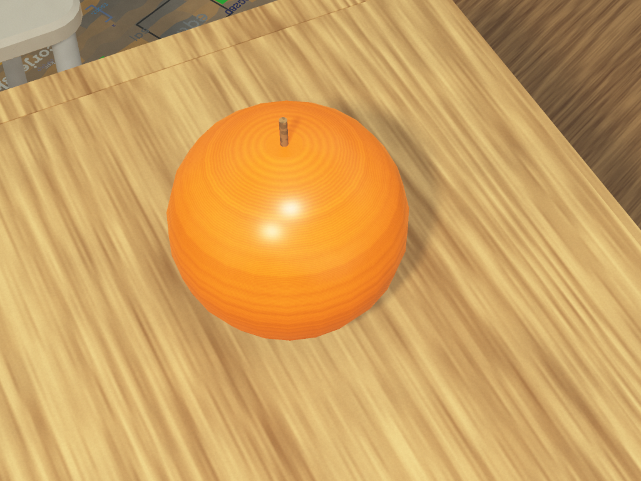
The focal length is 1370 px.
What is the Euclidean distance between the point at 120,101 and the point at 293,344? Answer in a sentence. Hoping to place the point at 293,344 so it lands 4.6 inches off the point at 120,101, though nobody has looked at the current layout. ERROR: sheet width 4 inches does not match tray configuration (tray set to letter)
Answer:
Between the point at 120,101 and the point at 293,344, the distance is 5.2 inches.
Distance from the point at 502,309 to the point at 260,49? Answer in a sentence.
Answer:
Taking depth into account, the point at 260,49 and the point at 502,309 are 6 inches apart.
